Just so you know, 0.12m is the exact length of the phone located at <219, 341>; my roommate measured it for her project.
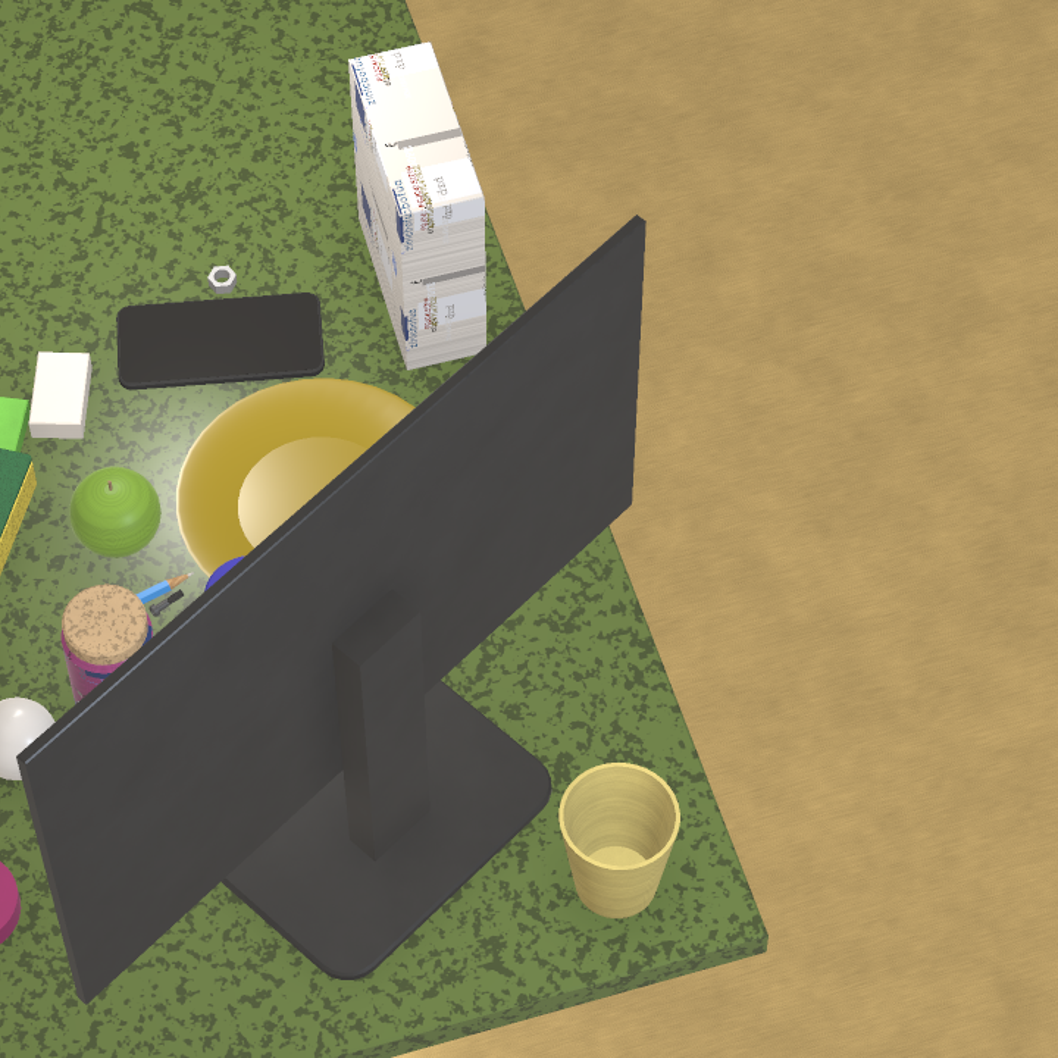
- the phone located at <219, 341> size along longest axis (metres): 0.12
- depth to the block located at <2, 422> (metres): 1.99
